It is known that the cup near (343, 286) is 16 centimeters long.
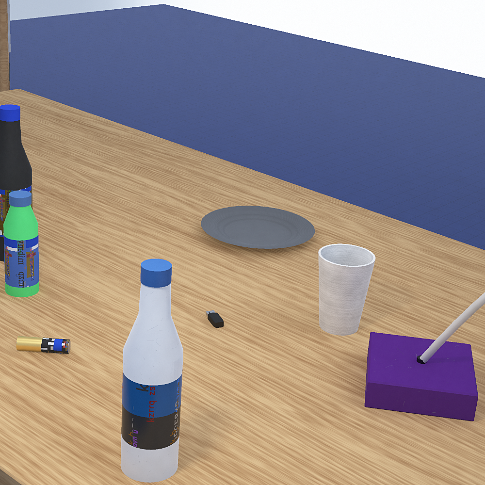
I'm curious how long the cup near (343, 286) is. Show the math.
Actual size = 16.0 cm (from the question)
So the length is 16.0 cm.
